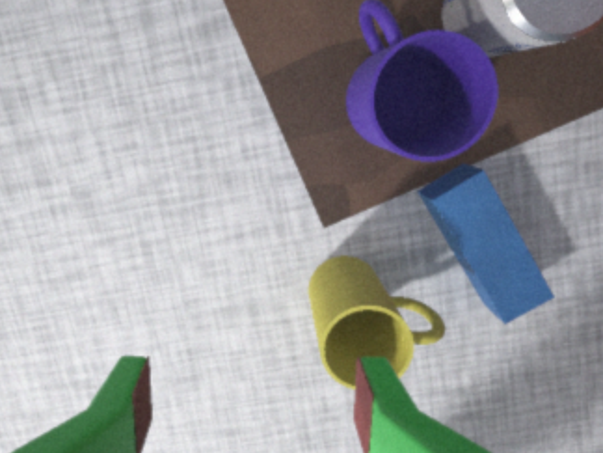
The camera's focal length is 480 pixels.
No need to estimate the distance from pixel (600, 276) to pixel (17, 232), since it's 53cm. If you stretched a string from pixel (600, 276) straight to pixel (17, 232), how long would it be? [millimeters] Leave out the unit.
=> 530
